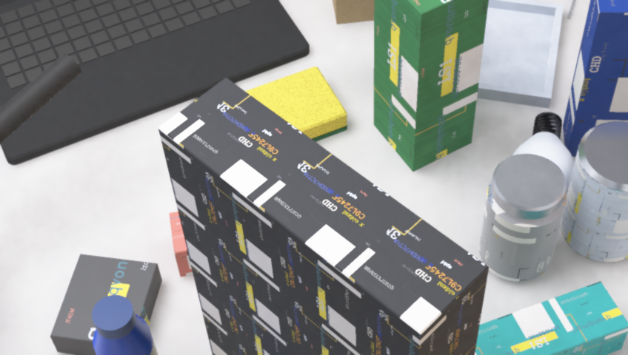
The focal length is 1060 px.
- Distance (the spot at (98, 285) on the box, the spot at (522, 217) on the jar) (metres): 0.36
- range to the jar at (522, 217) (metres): 0.84
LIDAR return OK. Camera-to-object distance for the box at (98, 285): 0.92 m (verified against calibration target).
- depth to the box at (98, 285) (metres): 0.92
